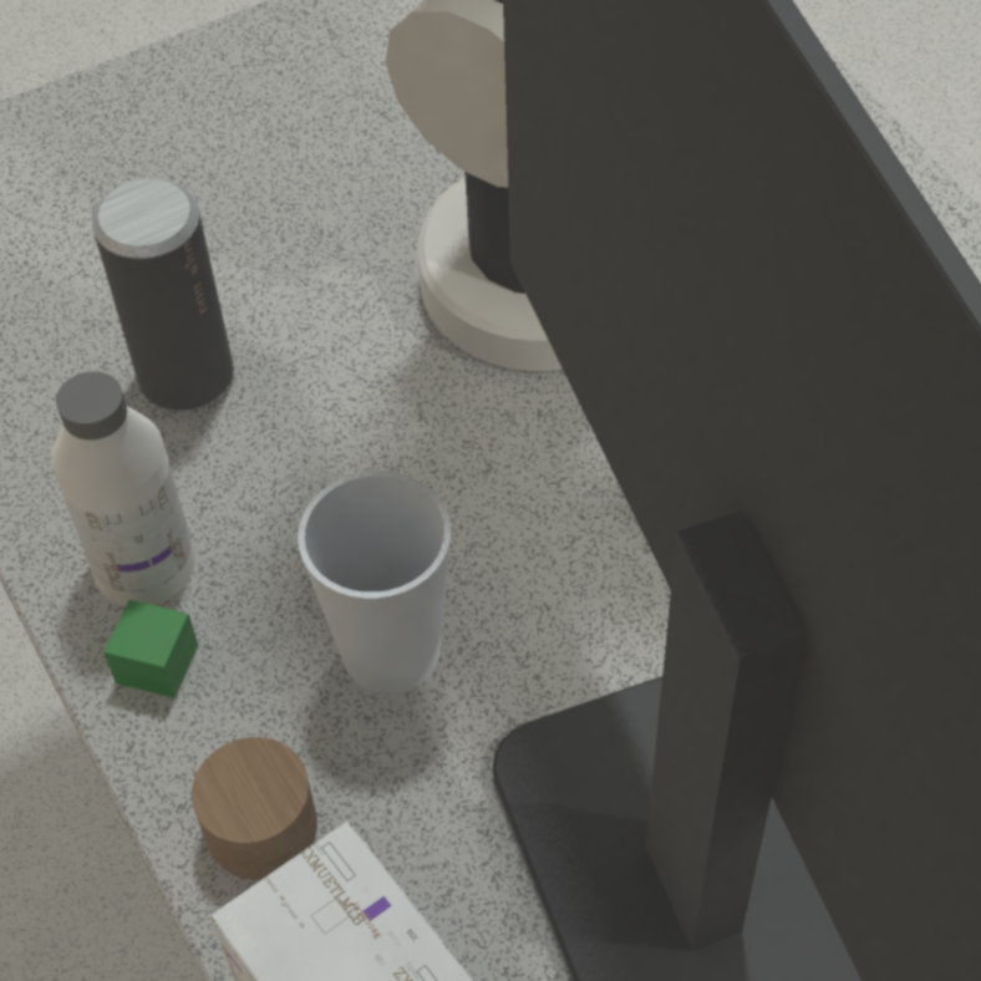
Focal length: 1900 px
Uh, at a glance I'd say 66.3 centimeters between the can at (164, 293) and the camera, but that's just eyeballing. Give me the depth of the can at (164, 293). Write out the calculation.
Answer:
Actual size ≈ 5.1 cm
Opposite edges: (115, 307), (215, 282)
Size in the image = √((215 − 115)² + (307 − 282)²) = 103 px
Depth = focal length × actual size / size in the image = 1900 × 5.1 / 103 = 94.1 cm
